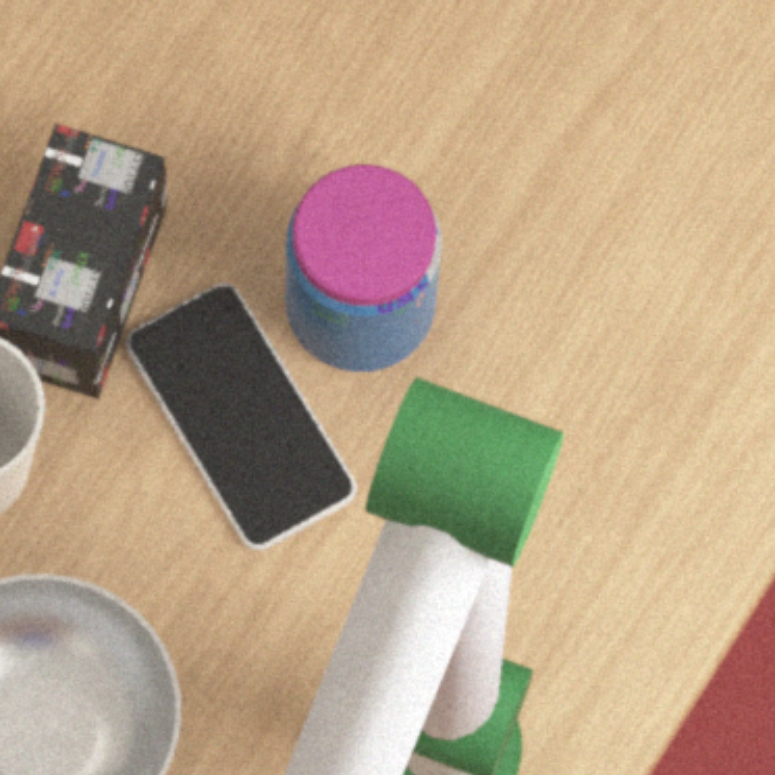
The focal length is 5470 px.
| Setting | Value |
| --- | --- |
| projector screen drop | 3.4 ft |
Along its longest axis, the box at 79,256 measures 0.4 ft.
